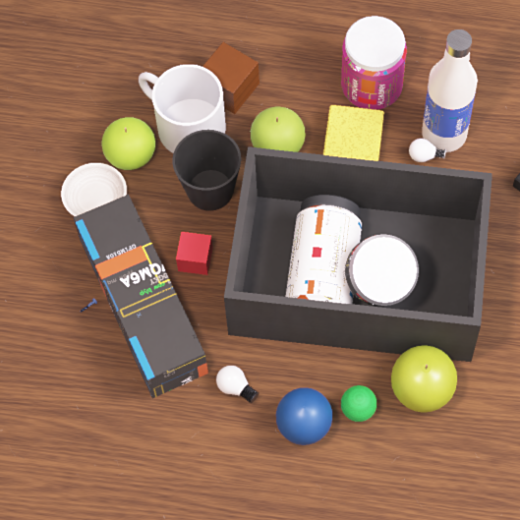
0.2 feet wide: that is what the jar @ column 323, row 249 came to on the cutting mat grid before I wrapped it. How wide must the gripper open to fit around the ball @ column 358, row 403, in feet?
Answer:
0.1
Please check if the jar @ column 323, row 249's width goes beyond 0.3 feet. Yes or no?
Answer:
no
